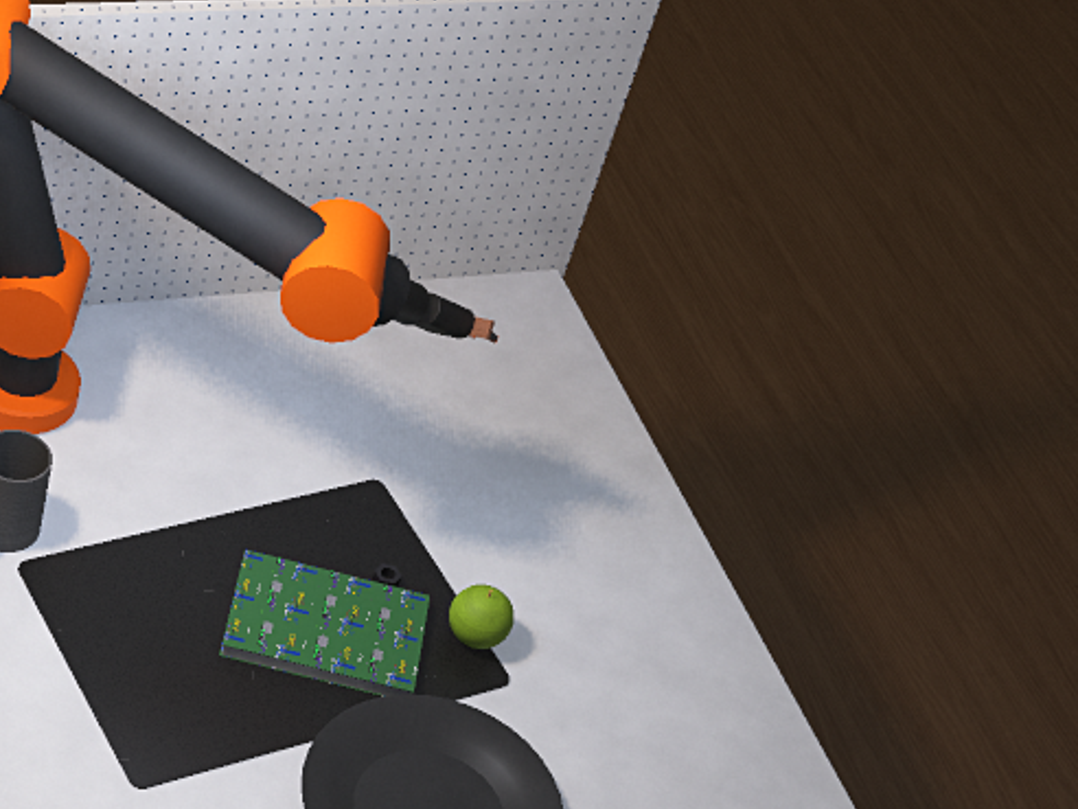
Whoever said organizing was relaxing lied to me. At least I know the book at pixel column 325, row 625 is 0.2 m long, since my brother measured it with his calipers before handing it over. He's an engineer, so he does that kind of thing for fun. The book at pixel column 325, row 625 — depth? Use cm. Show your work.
True span ≈ 20.0 cm (your figure)
Opposite edges: (234, 603), (419, 649)
Span in pixels = √((419 - 234)² + (649 - 603)²) = 191 px
Focal length ≈ 2580 px
Distance = focal length × true span / span in pixels = 2580 × 20.0 / 191 = 270.2 cm
